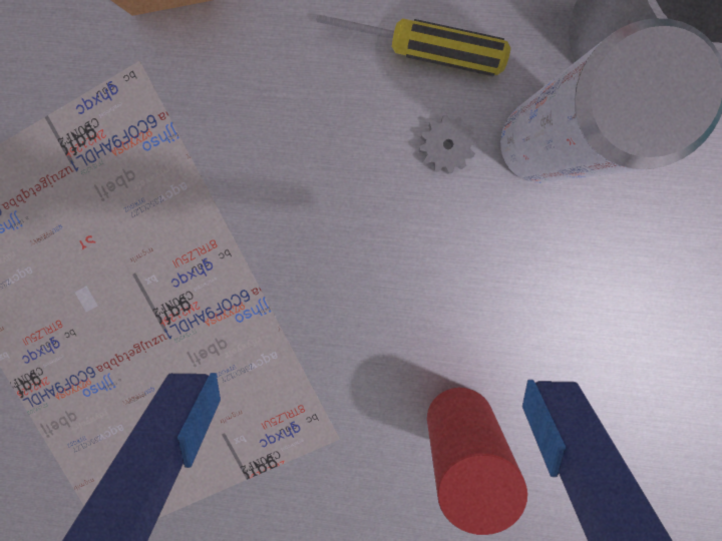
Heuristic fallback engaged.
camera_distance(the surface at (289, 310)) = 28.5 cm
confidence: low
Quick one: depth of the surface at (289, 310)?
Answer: 32.7 cm.
